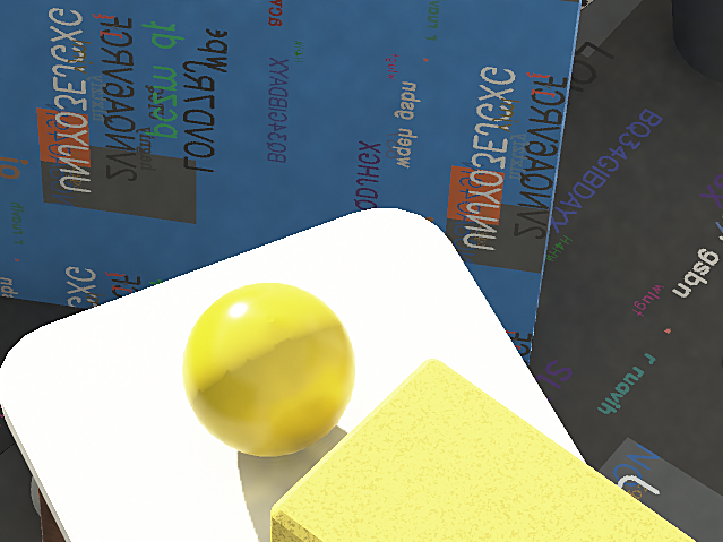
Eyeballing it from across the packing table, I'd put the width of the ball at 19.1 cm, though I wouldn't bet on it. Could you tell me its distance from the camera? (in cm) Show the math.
True size ≈ 4.2 cm
Endpoints: (207, 430), (330, 308)
Size in the image = sqrt((330 - 207)^2 + (430 - 308)^2) = 173 px
Focal length ≈ 3280 px
Depth = focal length * true size / size in the image = 3280 * 4.2 / 173 = 79.6 cm
